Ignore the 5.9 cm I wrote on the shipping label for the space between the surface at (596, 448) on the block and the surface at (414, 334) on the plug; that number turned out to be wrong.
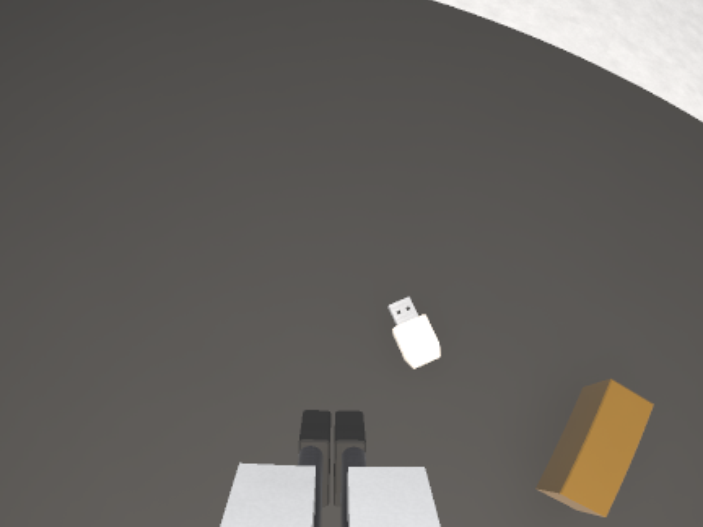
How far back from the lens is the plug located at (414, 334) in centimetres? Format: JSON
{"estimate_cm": 25}
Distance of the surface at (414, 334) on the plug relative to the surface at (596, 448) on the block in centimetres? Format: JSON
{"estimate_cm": 10.6}
